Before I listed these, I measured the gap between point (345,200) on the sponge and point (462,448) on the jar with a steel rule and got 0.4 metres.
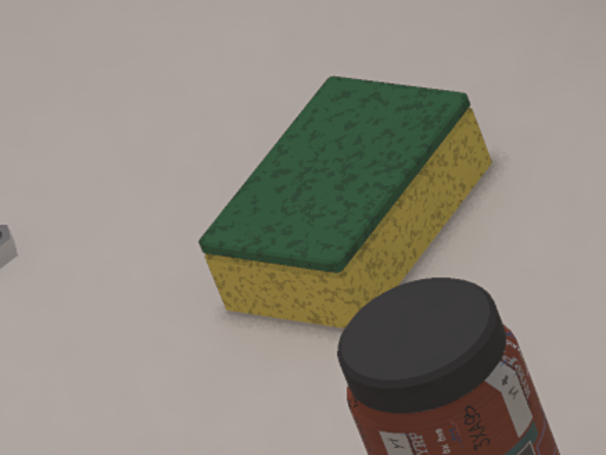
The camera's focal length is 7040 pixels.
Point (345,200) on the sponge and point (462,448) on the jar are 0.4 metres apart.
